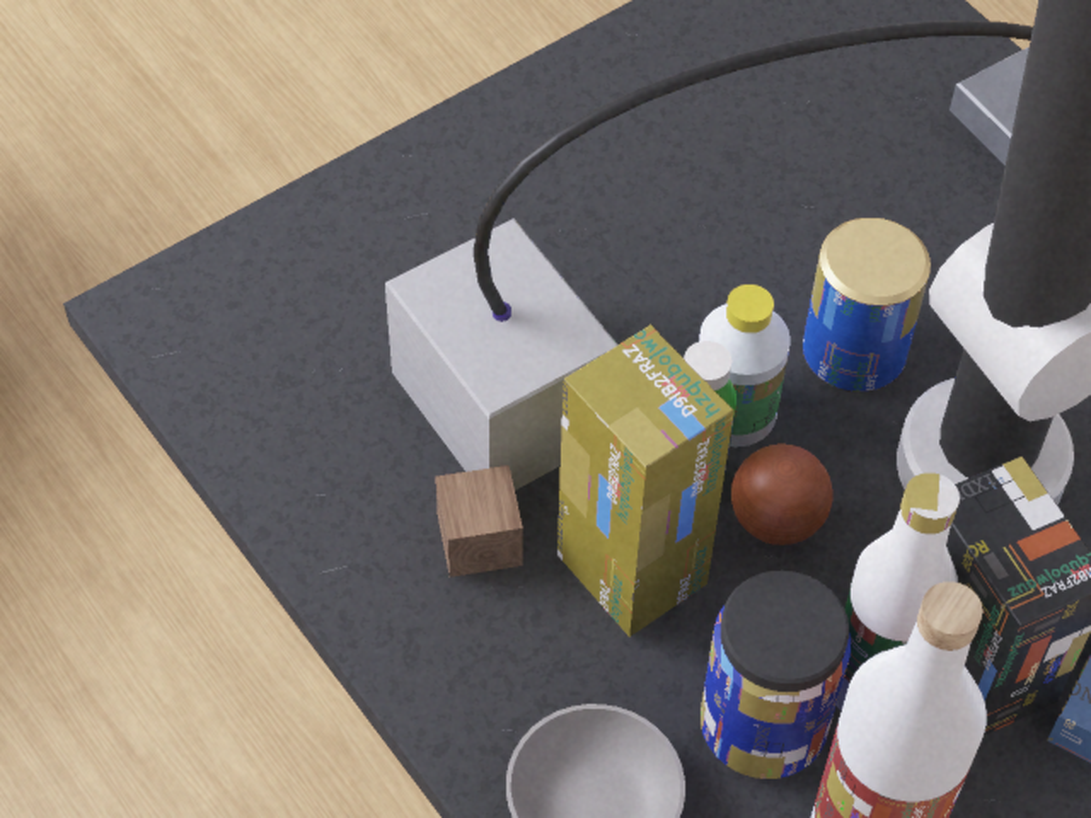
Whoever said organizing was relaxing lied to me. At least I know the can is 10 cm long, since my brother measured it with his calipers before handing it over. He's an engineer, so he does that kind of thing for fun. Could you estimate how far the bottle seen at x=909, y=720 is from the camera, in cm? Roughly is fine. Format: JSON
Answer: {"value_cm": 90}
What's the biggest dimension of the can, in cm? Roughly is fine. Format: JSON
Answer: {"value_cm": 10}
